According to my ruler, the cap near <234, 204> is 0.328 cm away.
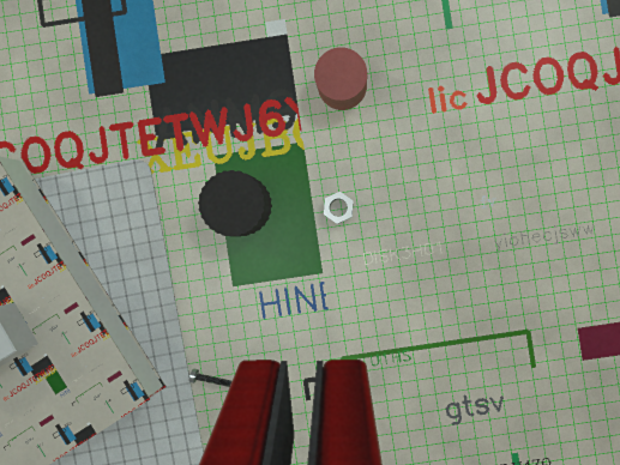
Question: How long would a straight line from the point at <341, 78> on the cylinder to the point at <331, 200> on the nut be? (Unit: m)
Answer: 0.081 m

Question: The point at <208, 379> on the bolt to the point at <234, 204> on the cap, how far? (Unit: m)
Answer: 0.124 m

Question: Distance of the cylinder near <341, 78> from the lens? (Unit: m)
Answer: 0.322 m

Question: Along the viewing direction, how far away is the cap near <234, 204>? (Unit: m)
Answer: I think there's been a mix-up: it looks like 0.328 m, not 0.328 cm.

